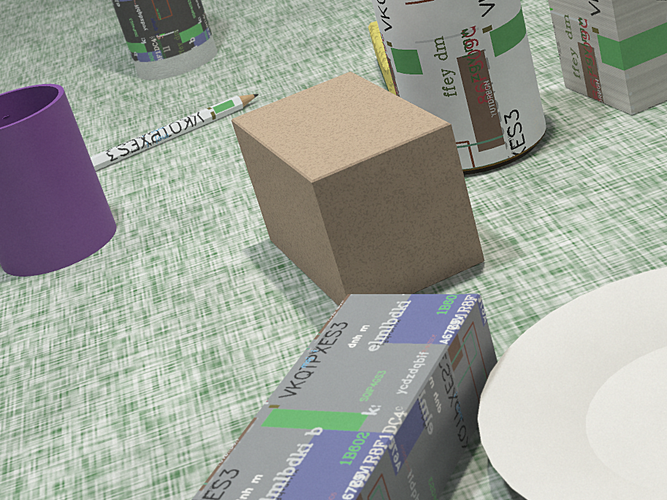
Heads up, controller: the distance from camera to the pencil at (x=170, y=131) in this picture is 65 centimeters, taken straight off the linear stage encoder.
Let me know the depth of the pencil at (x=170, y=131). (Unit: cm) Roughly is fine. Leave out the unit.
65
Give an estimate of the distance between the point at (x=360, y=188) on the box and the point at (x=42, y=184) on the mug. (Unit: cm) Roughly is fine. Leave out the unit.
17
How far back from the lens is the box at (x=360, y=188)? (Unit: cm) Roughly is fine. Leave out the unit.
42
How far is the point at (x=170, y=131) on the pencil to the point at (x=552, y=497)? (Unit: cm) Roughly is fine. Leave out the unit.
39
